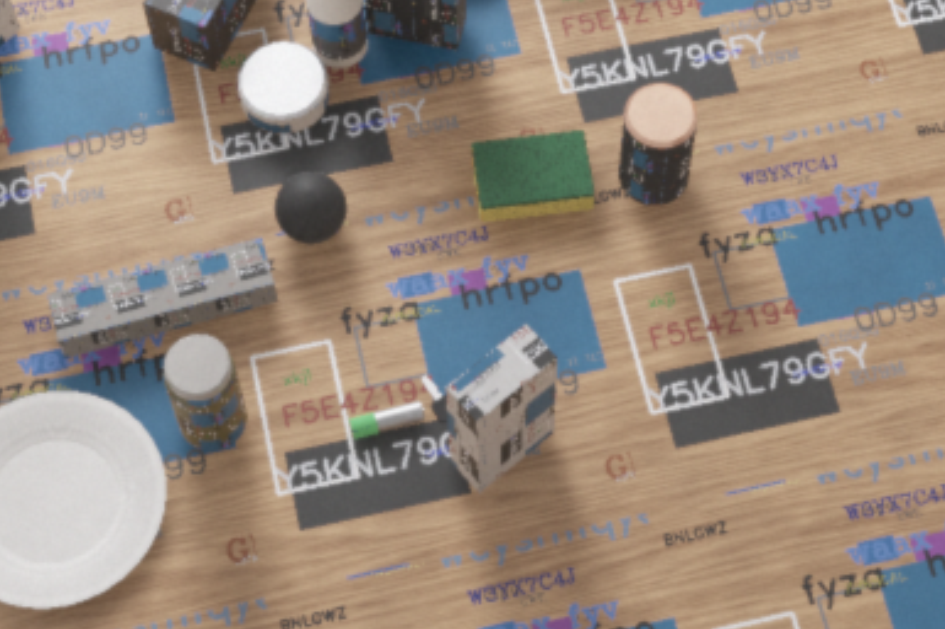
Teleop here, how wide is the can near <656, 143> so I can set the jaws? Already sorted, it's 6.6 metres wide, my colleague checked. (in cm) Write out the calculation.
6.6 metres can't be right, so I'll go by the picture.
Distance ≈ 205.4 cm
Edges: (621, 141), (689, 148)
Apparent size = √((689 − 621)² + (148 − 141)²) = 68 px
Focal length ≈ 2300 px
True size = distance × apparent size ÷ focal length = 205.4 × 68 ÷ 2300 = 6.1 cm
